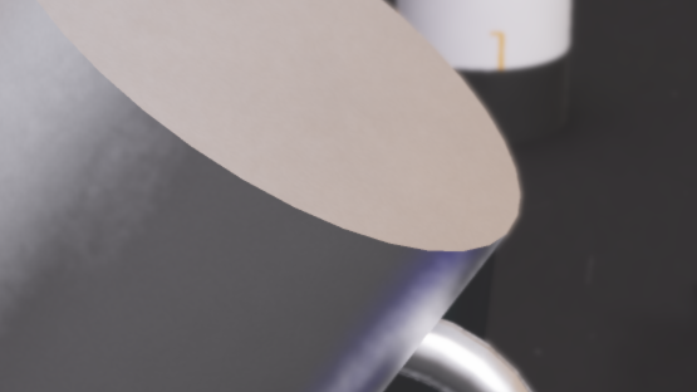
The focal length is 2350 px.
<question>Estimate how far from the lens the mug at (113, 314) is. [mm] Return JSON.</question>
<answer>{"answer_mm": 312}</answer>
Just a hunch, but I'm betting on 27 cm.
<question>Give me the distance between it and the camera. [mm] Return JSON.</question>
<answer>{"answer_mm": 312}</answer>
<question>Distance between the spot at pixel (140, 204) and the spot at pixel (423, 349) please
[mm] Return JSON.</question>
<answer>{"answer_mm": 63}</answer>
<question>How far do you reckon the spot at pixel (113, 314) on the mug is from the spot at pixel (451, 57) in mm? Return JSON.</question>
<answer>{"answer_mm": 869}</answer>
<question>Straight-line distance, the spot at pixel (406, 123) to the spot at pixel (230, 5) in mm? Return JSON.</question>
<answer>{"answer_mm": 31}</answer>
